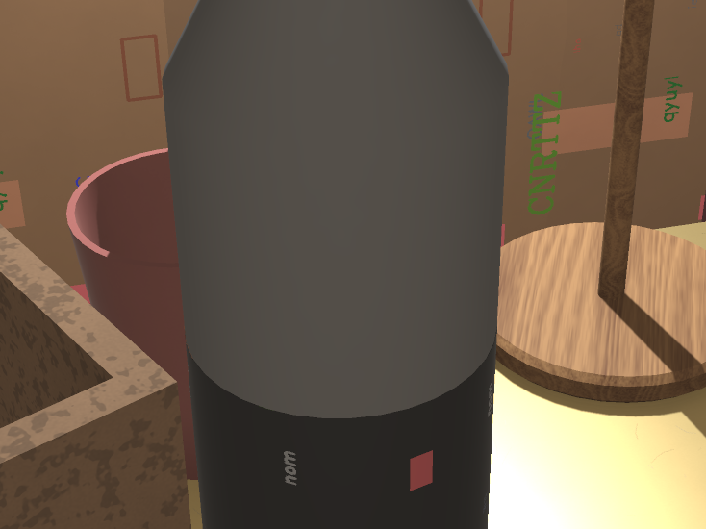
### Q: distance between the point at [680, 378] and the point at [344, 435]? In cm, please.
Around 27.8 cm, point to point.

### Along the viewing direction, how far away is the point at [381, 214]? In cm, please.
It's roughly 35.9 cm from the lens.

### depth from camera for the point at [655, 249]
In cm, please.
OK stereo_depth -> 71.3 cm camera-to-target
71.3 cm.

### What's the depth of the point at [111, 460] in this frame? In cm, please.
29.8 cm from the camera.

